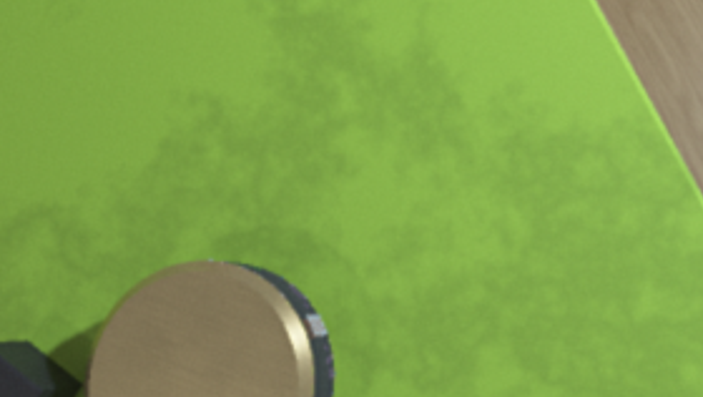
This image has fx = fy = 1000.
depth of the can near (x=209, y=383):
362 mm.
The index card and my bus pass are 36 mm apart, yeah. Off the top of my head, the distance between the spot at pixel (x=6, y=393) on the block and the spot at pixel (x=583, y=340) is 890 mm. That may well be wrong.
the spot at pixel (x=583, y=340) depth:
364 mm.
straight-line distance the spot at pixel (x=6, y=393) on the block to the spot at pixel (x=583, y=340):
211 mm.
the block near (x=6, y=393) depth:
387 mm.
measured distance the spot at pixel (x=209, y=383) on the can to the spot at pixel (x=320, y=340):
41 mm.
